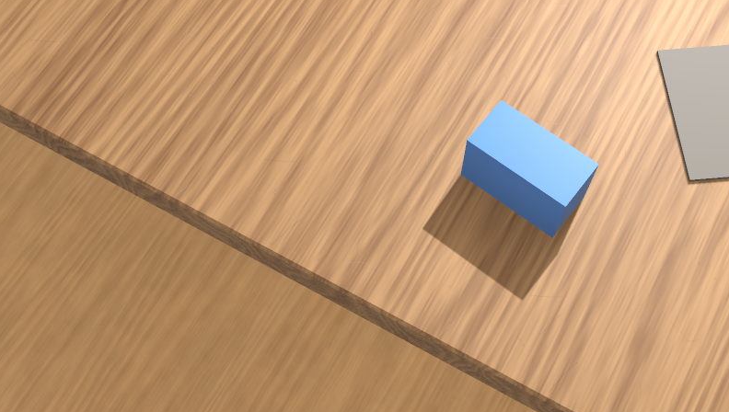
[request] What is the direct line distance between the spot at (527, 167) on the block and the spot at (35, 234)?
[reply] 86.8 centimetres.
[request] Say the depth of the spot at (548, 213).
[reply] 54 centimetres.
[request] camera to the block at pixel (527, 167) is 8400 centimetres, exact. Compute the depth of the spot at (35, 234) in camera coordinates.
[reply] 123.5 centimetres.
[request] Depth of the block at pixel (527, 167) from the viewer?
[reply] About 53 centimetres, going by the photo. Is 8400 centimetres a typo?
